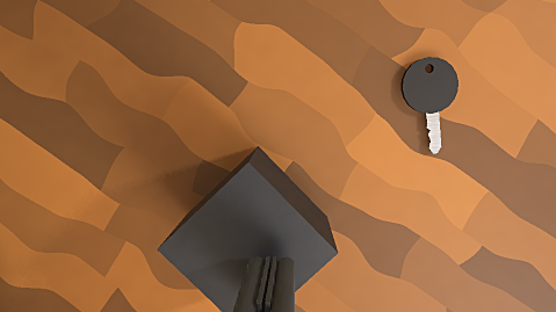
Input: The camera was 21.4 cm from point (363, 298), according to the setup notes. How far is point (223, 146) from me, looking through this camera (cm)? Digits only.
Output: 20.5
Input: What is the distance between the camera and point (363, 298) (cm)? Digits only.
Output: 21.4
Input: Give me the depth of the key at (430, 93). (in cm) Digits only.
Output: 19.5
